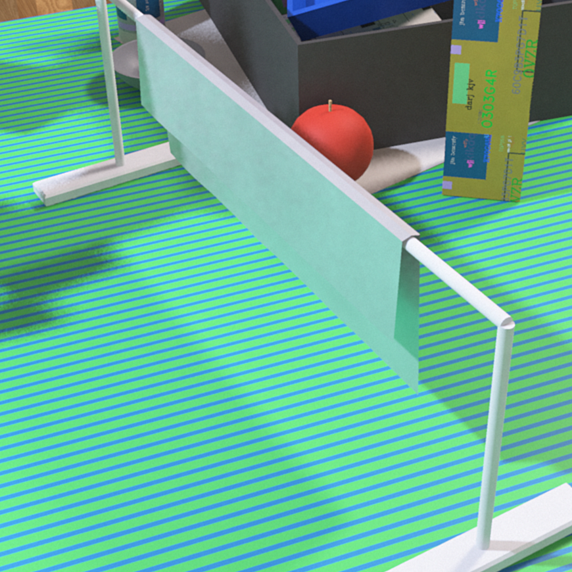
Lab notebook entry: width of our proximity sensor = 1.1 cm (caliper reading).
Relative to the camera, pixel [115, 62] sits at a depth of 127.3 cm.
